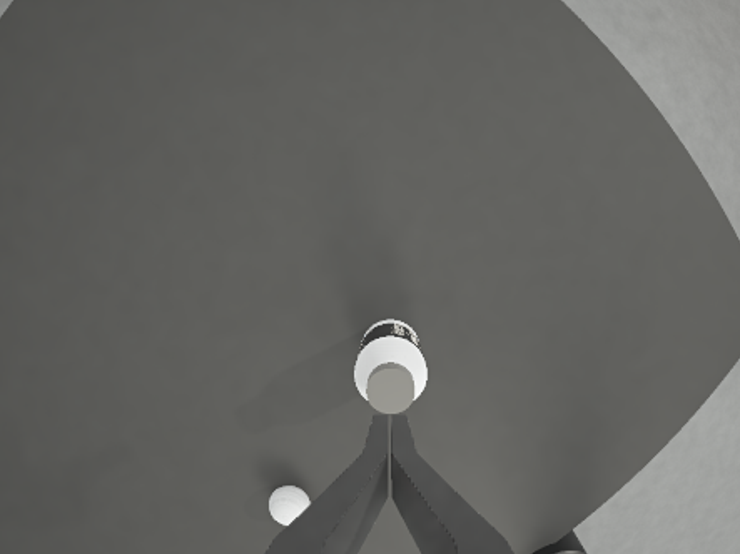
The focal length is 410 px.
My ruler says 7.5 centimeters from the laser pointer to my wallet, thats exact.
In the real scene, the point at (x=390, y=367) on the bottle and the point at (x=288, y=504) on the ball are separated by 19.4 centimeters, point to point.
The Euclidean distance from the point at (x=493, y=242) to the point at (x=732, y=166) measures 138.9 centimeters.
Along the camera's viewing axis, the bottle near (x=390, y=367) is 24.3 centimeters out.
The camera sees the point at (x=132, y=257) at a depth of 35.3 centimeters.
